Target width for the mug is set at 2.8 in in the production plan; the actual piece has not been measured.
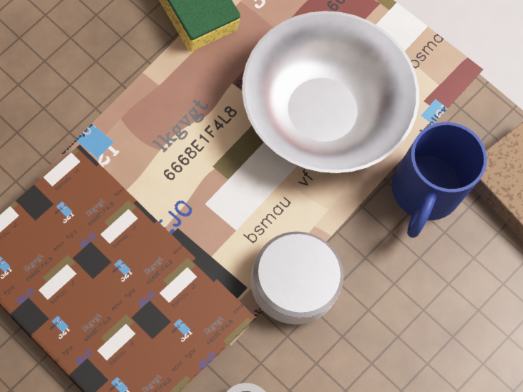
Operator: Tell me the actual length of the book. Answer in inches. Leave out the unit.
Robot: 9.6
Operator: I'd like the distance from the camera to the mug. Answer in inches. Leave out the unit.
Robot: 46
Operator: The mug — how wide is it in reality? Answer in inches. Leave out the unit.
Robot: 2.7
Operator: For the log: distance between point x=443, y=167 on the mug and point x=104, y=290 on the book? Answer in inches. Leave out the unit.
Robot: 14.2
